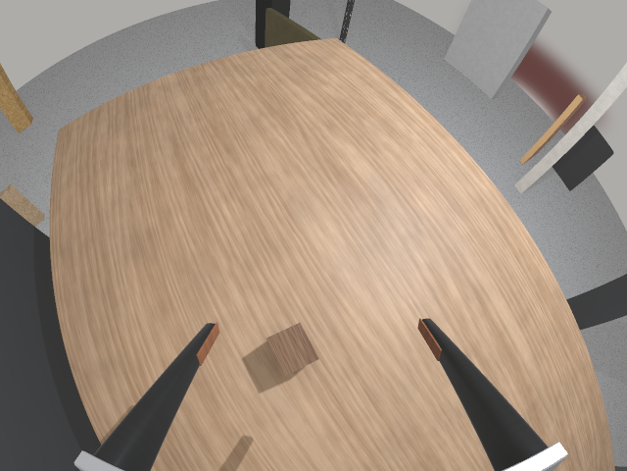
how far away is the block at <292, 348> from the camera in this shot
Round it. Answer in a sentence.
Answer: The camera sees the block at <292, 348> at a depth of 21 cm.
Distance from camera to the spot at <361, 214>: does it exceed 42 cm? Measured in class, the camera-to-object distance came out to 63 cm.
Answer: yes
